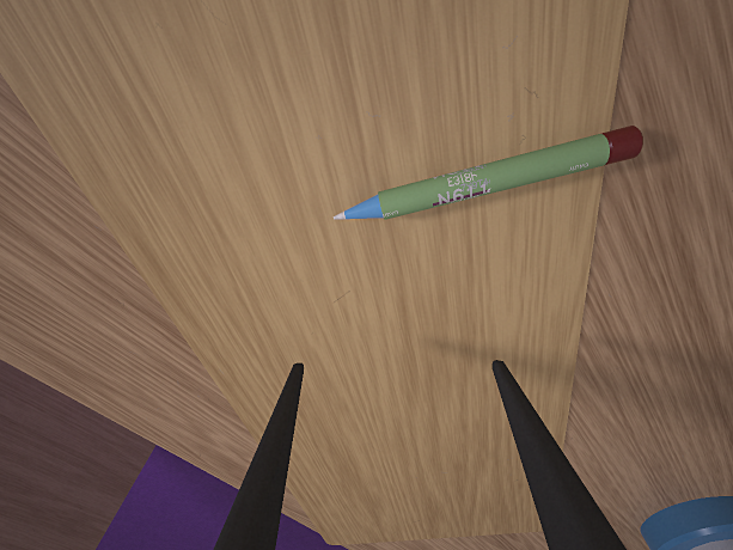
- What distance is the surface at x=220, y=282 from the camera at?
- Around 16.2 cm.
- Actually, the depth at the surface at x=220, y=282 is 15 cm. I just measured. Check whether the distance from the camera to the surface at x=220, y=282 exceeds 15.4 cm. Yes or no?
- No.
